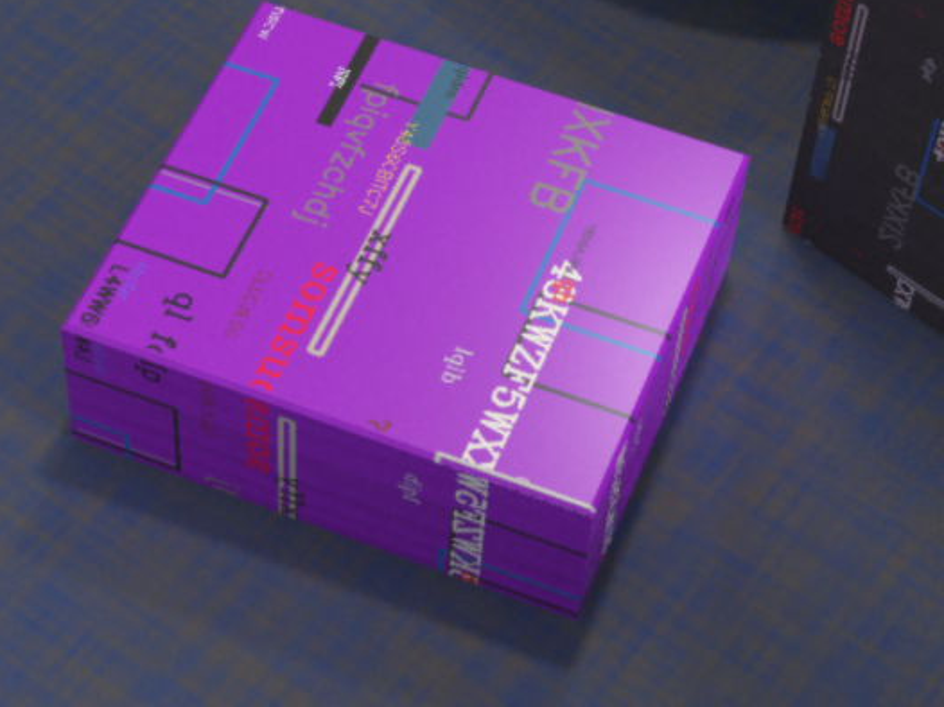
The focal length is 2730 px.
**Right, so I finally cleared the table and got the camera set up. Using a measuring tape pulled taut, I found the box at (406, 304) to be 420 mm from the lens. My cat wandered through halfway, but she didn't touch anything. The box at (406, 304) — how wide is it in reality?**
around 90 mm

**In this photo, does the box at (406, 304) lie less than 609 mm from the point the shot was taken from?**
yep

